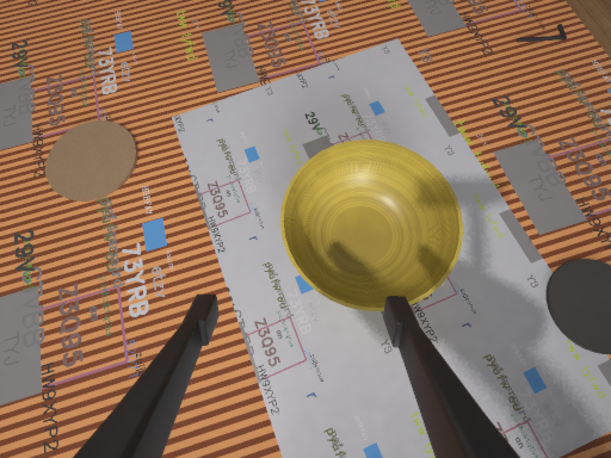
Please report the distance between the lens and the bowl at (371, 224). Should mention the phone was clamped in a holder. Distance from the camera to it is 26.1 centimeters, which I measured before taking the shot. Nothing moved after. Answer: 26.1 centimeters.
